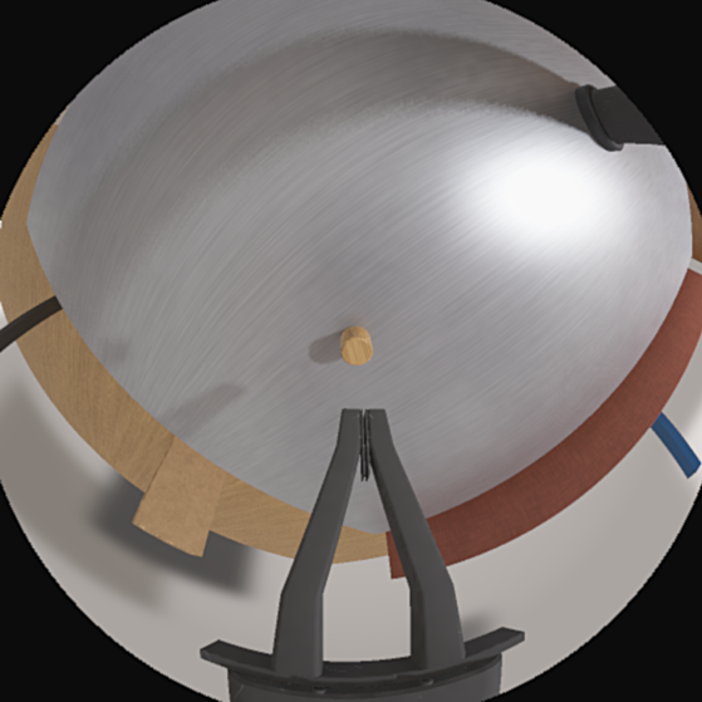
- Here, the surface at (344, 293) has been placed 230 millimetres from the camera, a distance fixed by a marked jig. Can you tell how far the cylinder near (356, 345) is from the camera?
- approximately 225 millimetres
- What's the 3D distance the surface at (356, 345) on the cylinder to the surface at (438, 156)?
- approximately 212 millimetres
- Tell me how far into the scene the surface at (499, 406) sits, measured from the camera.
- approximately 323 millimetres
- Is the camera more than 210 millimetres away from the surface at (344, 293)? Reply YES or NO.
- YES
